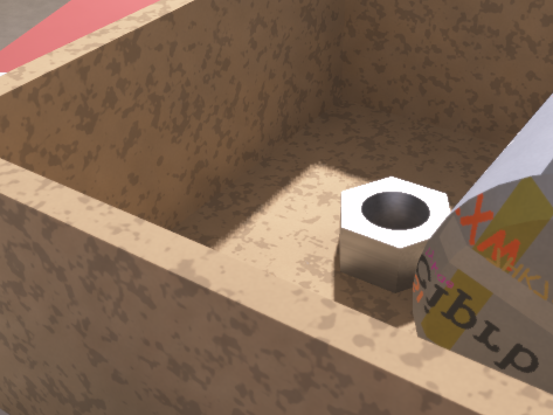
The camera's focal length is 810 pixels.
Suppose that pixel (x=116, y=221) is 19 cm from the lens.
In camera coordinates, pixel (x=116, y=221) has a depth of 19 cm.
